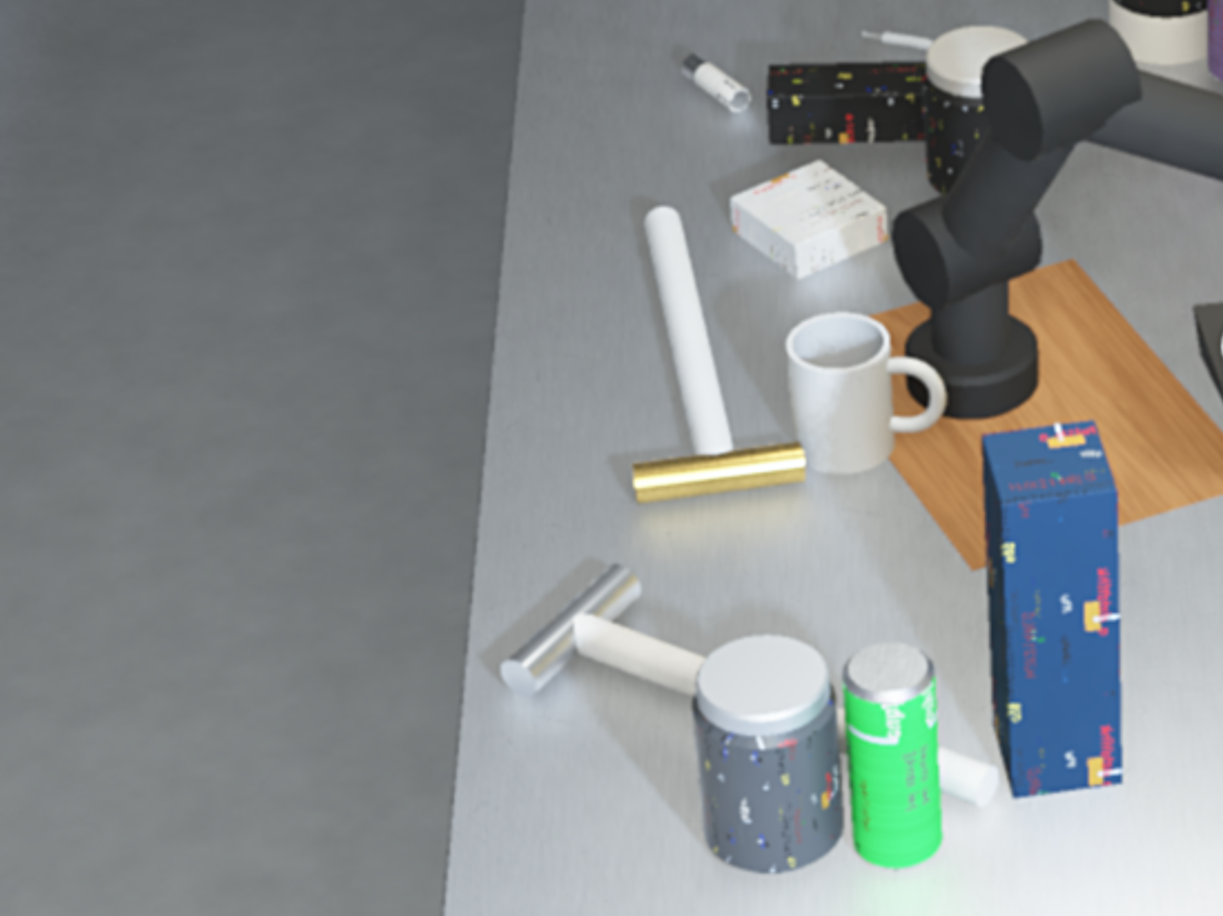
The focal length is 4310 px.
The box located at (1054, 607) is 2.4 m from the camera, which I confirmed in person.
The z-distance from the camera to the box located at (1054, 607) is 2.4 m.
